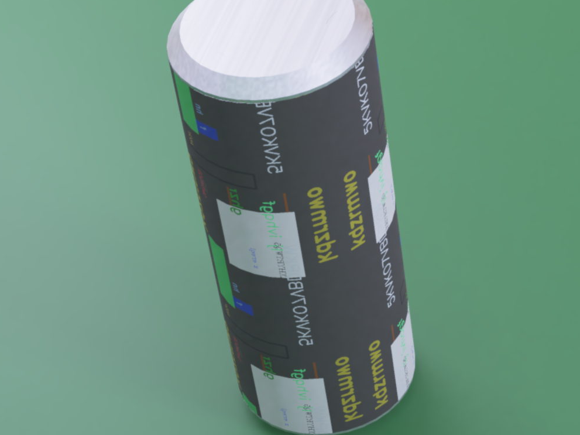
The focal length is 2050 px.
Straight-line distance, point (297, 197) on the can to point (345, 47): 4.2 centimeters.
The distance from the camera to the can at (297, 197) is 52.7 centimeters.
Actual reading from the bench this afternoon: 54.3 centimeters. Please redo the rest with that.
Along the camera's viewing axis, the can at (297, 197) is 54.3 centimeters out.
